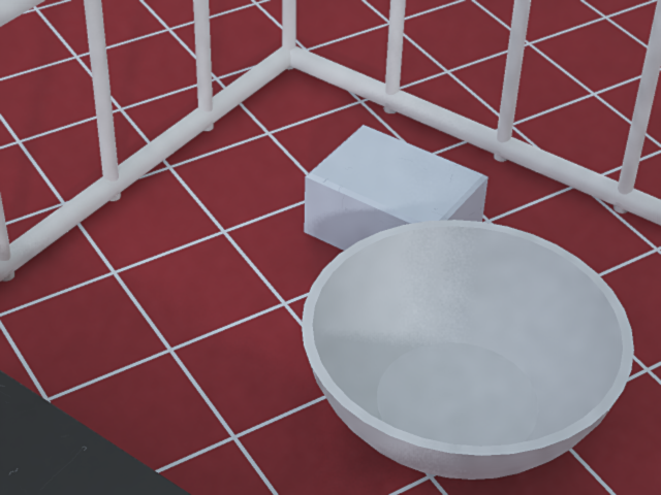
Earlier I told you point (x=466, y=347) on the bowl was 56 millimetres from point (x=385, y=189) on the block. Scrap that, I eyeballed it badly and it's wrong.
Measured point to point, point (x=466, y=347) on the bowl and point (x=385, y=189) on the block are 58 millimetres apart.
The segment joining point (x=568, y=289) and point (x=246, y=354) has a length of 99 millimetres.
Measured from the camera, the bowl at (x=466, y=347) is 413 millimetres away.
